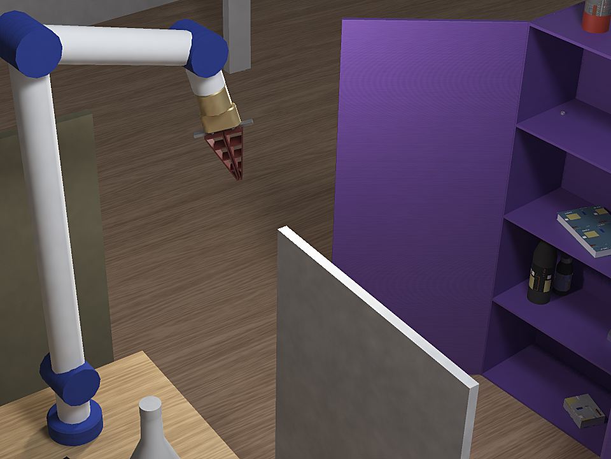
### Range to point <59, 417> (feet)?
6.3 ft

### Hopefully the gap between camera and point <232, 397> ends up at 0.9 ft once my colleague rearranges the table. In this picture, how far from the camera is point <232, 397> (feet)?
10.1 ft

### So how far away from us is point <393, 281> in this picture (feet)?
9.8 ft

